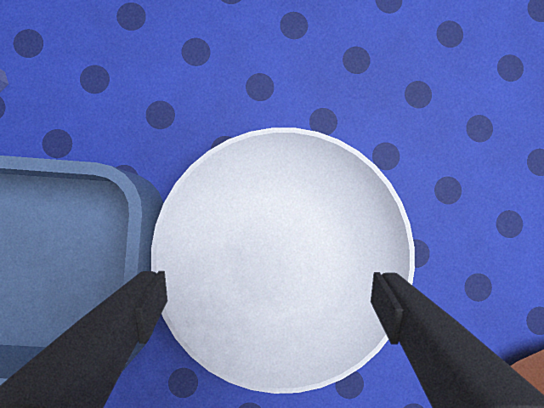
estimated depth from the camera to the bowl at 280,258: 234 mm.
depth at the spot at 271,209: 235 mm.
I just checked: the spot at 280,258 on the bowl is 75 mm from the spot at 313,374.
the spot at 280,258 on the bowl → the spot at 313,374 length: 75 mm.
